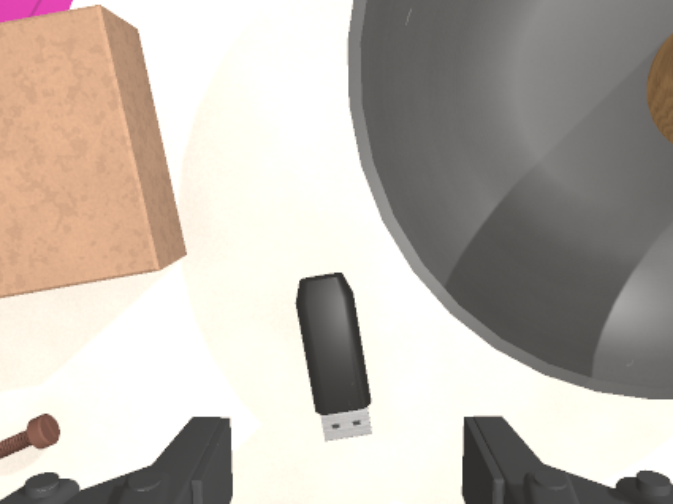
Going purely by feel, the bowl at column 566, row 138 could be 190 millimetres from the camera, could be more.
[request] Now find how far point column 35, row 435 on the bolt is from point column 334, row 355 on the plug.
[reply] 90 millimetres
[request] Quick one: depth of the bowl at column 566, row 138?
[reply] 161 millimetres
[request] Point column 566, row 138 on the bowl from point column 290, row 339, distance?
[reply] 98 millimetres
